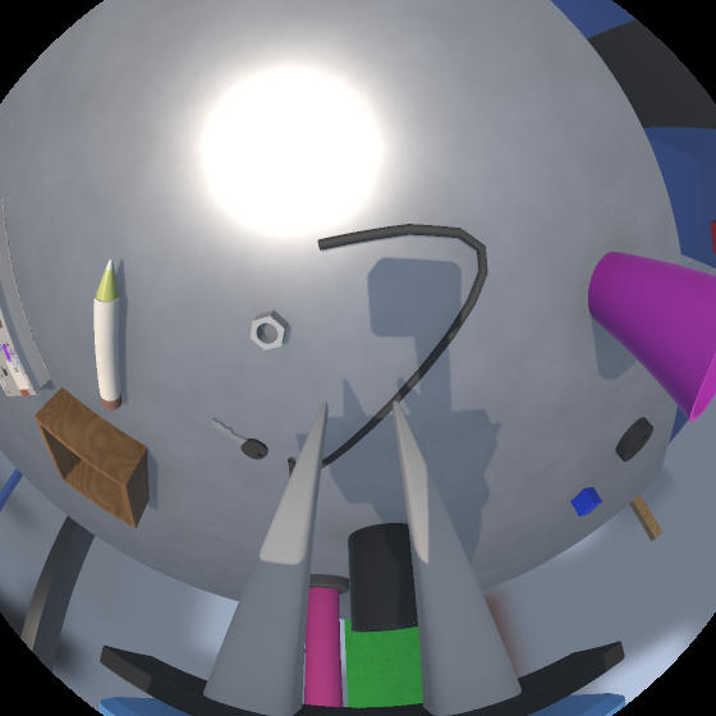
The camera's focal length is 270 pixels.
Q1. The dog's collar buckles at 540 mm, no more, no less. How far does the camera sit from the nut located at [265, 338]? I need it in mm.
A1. around 131 mm

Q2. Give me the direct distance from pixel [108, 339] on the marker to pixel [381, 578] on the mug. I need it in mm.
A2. around 277 mm

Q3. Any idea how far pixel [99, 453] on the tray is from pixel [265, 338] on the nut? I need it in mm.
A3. around 183 mm

